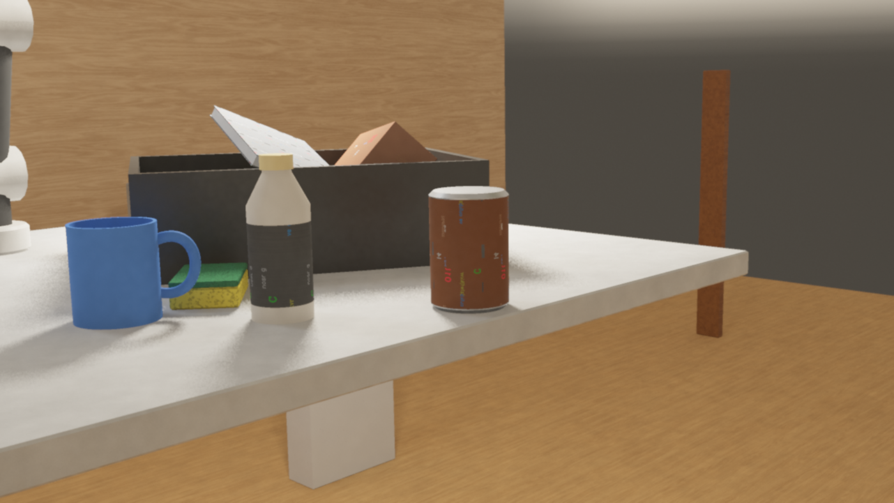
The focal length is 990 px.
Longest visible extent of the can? approx. 4.5 in
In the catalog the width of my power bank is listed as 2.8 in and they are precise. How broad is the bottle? approx. 2.2 in
